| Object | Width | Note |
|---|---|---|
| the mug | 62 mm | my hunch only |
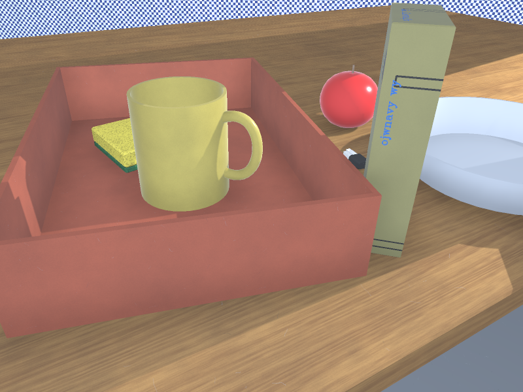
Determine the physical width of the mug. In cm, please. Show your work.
Depth: about 39.5 cm
Edges: (134, 150), (259, 131)
Size in the image = sqrt((259 - 134)^2 + (150 - 131)^2) = 126 px
Focal length: about 440 px
True size = depth * size in the image / focal length = 39.5 * 126 / 440 = 11.3 cm
